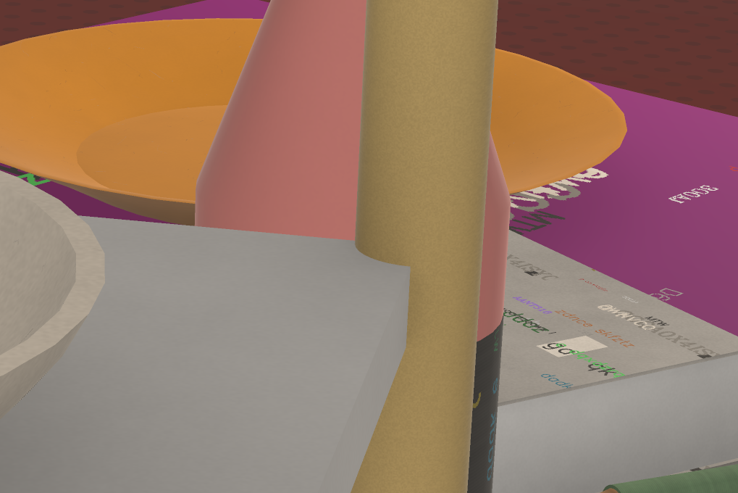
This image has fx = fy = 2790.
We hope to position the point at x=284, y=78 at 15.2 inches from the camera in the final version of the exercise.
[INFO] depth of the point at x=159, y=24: 43.7 inches
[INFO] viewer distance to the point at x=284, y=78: 20 inches
